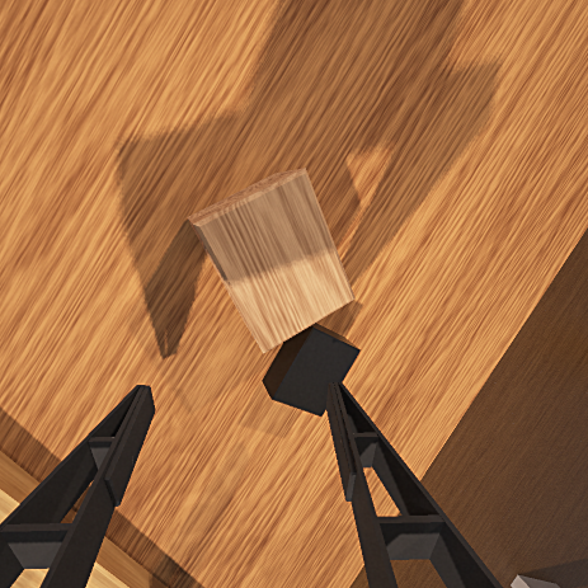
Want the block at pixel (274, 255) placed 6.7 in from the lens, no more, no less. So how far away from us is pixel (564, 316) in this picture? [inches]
I'd say 63 in.
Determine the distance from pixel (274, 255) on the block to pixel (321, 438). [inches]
That's roughly 4.7 in.
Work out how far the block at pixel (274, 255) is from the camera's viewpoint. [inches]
4.1 in from the camera.
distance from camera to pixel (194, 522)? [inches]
The depth is 6.5 in.
